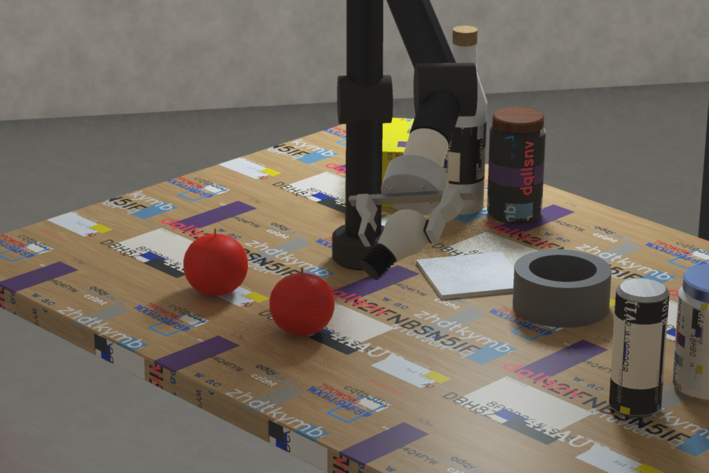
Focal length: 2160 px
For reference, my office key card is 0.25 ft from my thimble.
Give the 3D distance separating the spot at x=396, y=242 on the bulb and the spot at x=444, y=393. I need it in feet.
0.7 ft
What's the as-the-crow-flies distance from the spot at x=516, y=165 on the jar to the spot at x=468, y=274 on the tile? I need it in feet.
0.6 ft
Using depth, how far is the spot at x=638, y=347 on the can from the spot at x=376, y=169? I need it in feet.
1.5 ft
